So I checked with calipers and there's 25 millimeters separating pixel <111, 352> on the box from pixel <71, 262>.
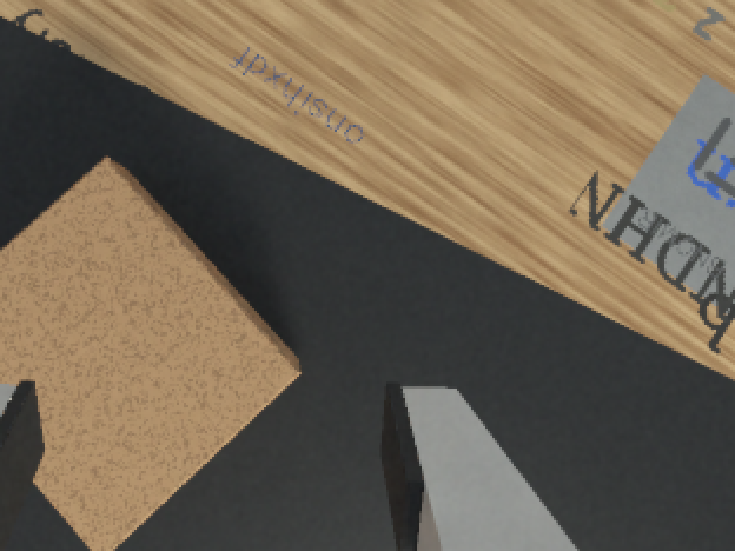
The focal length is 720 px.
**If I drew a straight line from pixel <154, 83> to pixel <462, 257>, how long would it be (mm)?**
~106 millimeters

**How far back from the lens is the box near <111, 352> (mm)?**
~180 millimeters

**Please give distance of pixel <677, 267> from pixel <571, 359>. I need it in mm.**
~42 millimeters

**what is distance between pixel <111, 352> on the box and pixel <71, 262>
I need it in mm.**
25 millimeters

